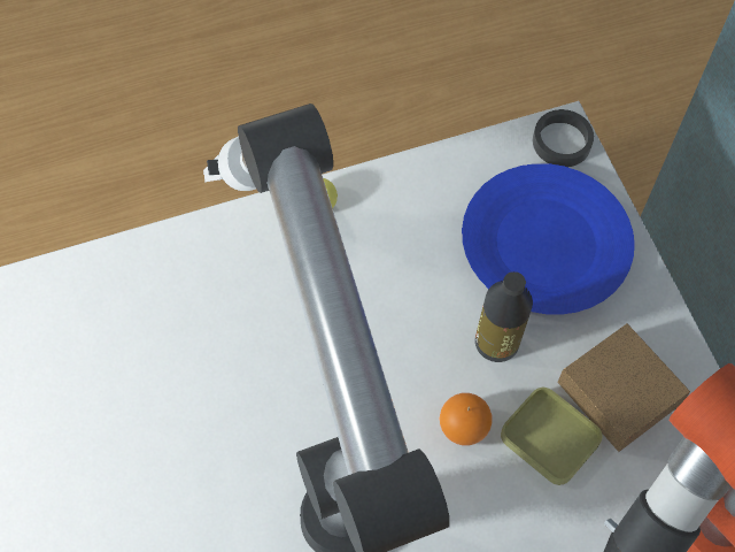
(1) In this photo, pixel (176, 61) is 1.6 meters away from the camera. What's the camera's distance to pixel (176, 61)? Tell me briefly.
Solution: The camera is separated from pixel (176, 61) by 1.6 meters.
